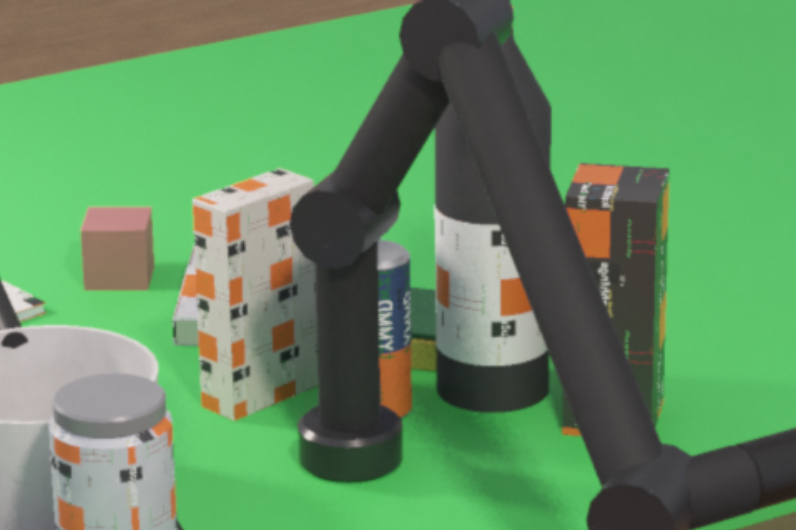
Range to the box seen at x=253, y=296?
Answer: 2.36 m
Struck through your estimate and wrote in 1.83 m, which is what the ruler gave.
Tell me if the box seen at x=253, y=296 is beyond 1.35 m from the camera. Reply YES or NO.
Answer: YES
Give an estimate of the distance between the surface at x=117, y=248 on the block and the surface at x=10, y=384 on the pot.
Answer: 0.24 m
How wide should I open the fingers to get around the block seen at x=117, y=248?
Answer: 0.05 m
